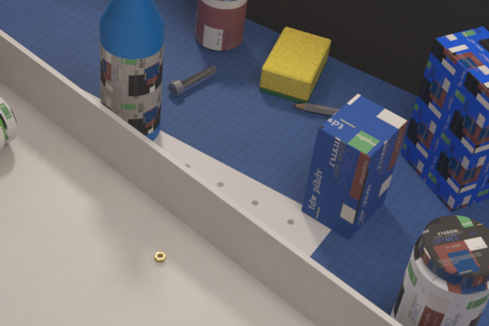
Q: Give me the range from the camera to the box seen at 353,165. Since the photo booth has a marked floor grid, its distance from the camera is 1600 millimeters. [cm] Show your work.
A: Depth ≈ 160.0 cm (your figure)
Answer: 160.0 cm
